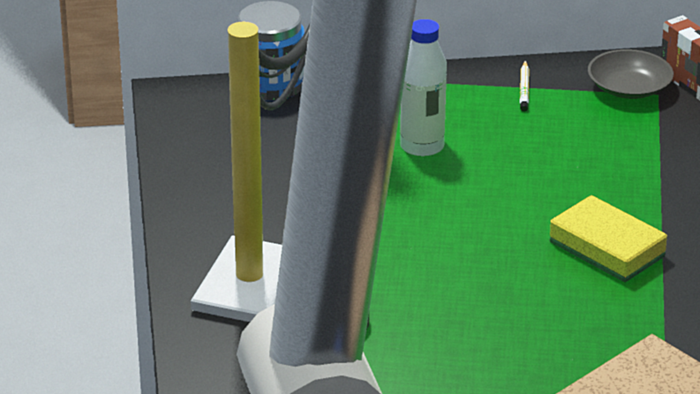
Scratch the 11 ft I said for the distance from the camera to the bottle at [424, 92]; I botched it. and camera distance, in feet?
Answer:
8.2 ft
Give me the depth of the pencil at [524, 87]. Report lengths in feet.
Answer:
8.7 ft
